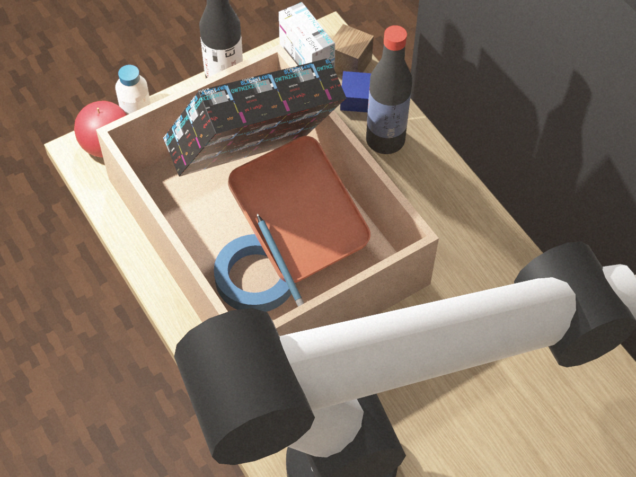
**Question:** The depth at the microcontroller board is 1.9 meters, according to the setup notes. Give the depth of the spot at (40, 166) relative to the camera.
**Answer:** It's 2.81 meters away.

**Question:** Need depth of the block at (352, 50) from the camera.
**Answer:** The camera is 1.74 meters from the block at (352, 50).

